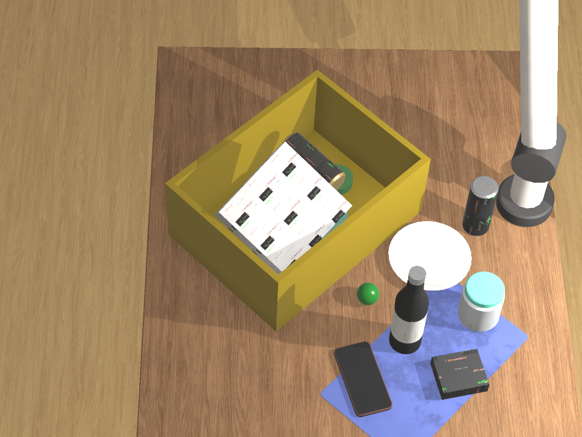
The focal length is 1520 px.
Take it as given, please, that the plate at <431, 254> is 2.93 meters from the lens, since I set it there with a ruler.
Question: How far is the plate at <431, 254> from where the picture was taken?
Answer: 2.93 meters

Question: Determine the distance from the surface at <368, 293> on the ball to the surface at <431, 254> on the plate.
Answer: 0.18 meters

